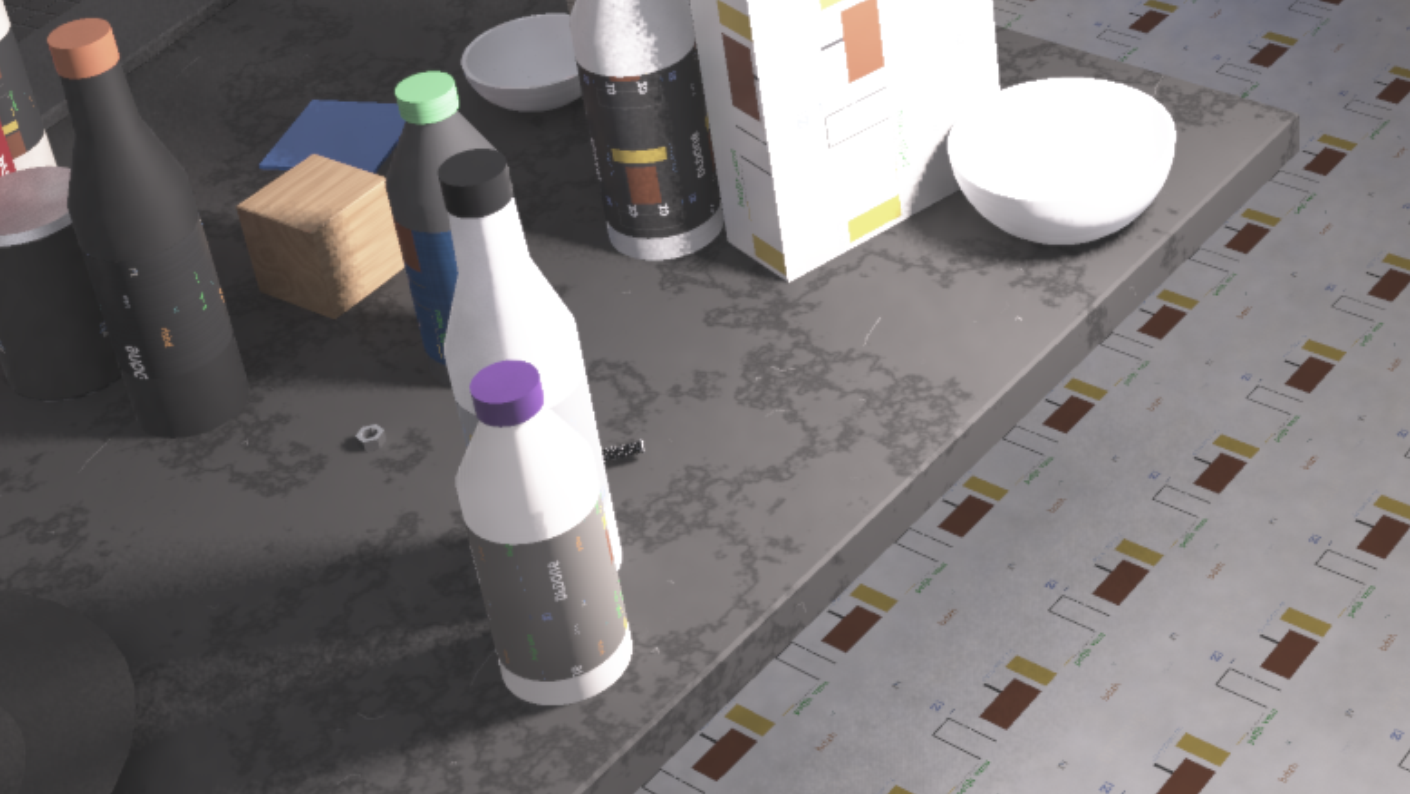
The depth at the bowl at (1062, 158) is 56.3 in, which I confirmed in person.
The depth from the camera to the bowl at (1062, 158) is 56.3 in.
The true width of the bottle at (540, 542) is 2.3 in.
